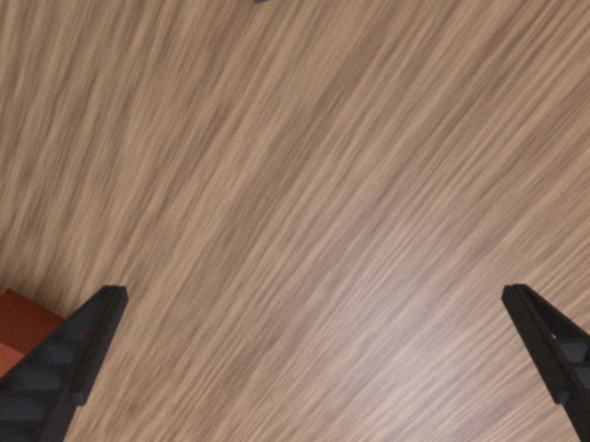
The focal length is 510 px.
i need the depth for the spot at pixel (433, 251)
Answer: 19.4 centimetres
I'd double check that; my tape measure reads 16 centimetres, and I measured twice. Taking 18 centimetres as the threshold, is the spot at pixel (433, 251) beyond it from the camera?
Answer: no
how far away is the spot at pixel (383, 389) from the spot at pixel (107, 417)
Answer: 11 centimetres
